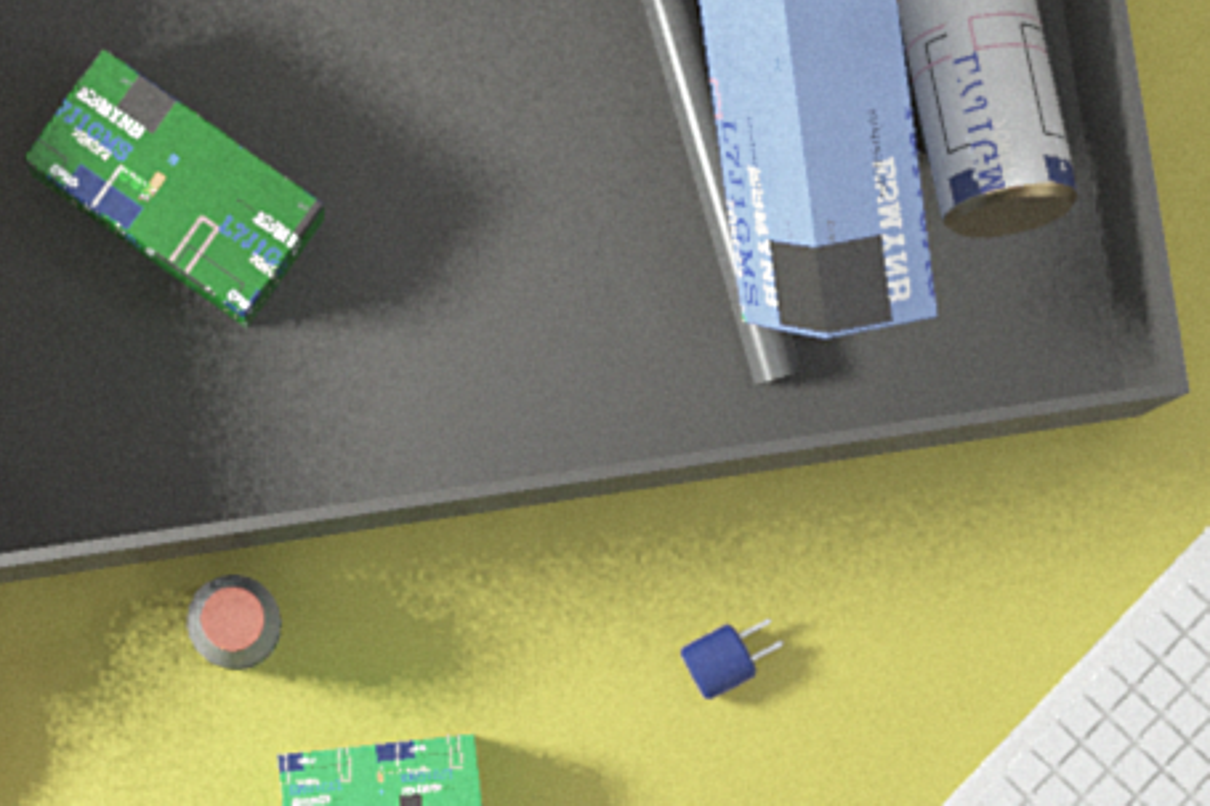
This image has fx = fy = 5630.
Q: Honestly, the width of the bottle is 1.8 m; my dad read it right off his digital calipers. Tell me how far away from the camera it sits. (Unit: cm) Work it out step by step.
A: 1.8 m can't be right, so I'll go by the picture.
Real size ≈ 4.7 cm
Edges: (200, 589), (268, 656)
Size in pixels = √((268 − 200)² + (656 − 589)²) = 95 px
Depth = focal length × real size / size in pixels = 5630 × 4.7 / 95 = 278.5 cm
